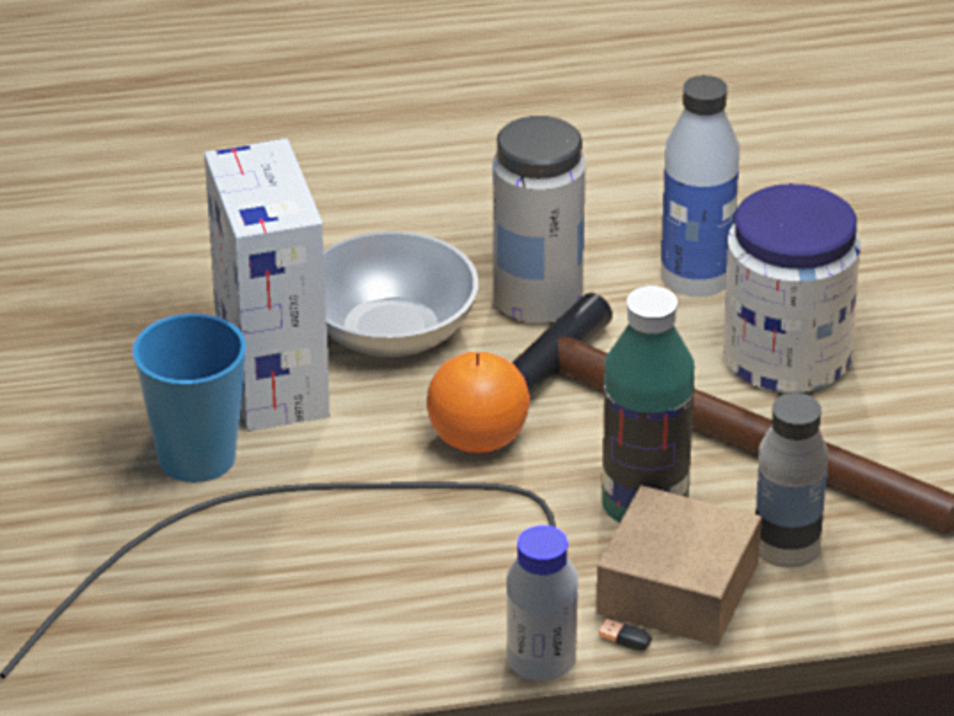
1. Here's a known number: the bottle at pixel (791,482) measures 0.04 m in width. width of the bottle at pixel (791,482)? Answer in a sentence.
The span of the bottle at pixel (791,482) from edge to edge is 0.04 m.
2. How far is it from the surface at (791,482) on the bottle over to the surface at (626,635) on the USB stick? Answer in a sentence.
Taking depth into account, the surface at (791,482) on the bottle and the surface at (626,635) on the USB stick are 0.13 m apart.
